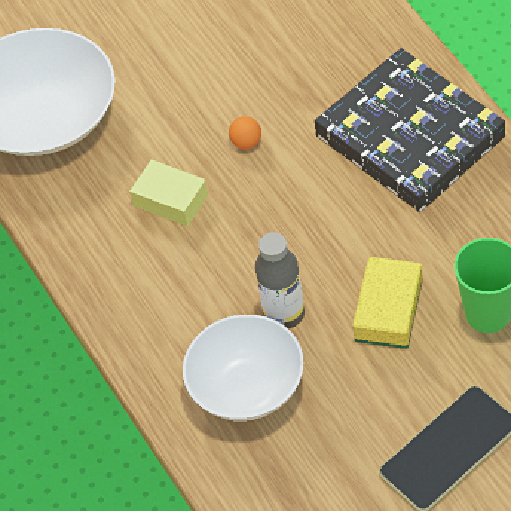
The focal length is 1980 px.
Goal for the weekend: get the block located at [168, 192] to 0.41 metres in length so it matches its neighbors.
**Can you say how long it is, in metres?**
0.08 metres

